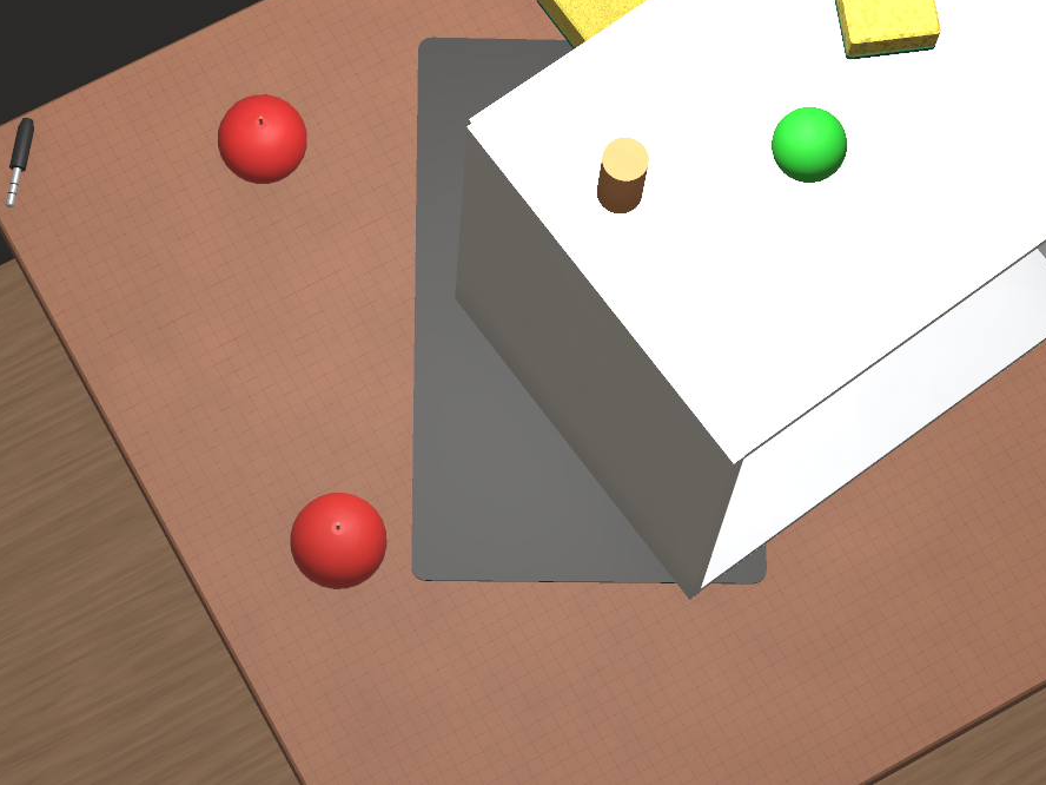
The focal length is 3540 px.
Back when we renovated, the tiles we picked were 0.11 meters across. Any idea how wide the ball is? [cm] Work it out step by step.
Depth: about 224.6 cm
Edges: (772, 144), (846, 144)
Size in pixels = 846 - 772 = 74 px
True size = depth * size in pixels / focal length = 224.6 * 74 / 3540 = 4.7 cm
